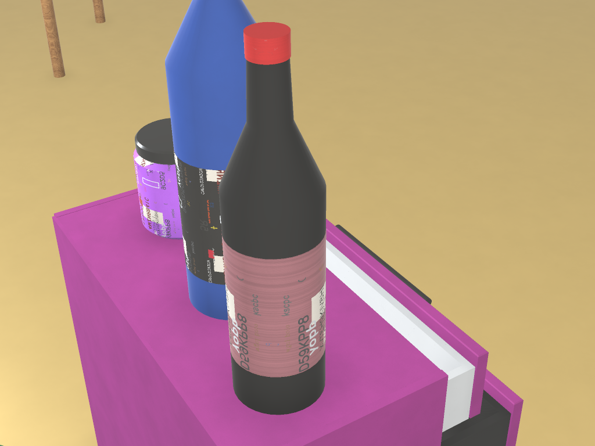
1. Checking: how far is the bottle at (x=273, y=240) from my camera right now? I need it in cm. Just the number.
59.1
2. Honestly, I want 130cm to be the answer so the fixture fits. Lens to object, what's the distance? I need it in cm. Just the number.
59.1
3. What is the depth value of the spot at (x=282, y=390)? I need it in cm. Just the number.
66.8
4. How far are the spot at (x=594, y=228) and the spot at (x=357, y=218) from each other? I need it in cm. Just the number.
42.2
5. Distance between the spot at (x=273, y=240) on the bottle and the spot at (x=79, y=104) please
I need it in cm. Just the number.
151.9
